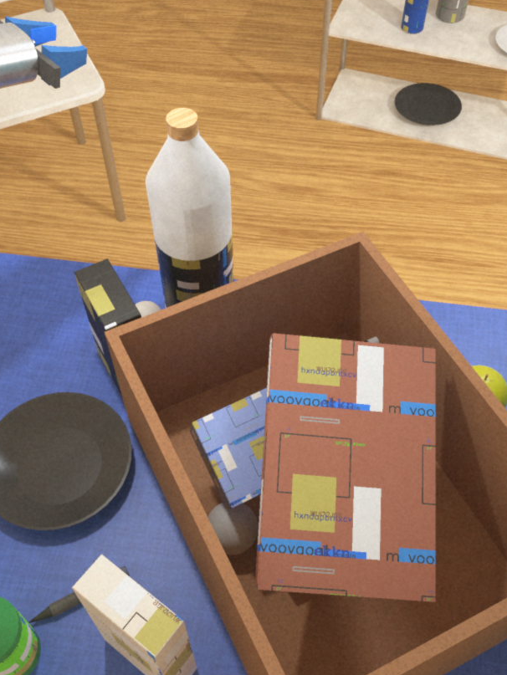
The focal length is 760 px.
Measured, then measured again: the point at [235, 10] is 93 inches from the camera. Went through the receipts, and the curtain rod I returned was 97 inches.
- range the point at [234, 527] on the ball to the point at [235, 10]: 82.5 inches.
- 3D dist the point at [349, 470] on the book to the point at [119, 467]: 9 inches.
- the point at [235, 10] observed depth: 93 inches.
